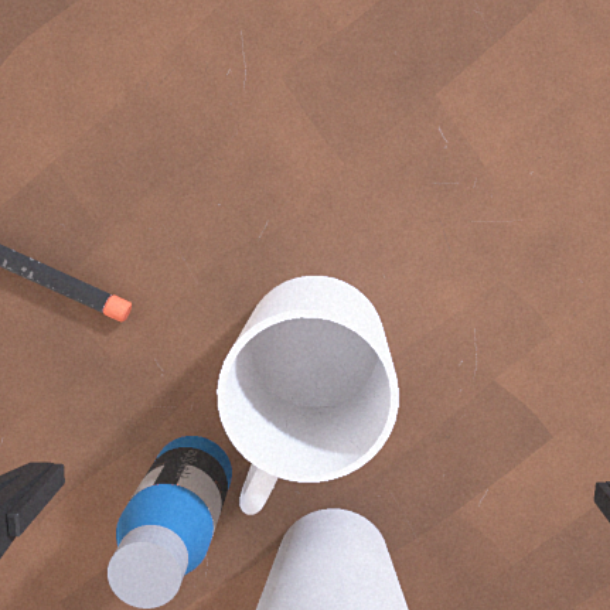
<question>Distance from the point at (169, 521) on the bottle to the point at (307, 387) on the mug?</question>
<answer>9.9 centimeters</answer>
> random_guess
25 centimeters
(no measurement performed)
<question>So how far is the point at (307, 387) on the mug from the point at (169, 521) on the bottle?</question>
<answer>9.9 centimeters</answer>
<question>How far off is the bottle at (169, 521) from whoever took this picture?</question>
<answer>28.7 centimeters</answer>
